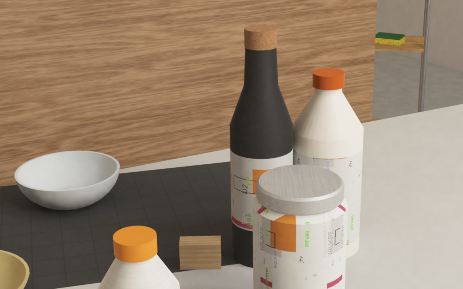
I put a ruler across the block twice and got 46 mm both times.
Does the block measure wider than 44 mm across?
Yes.
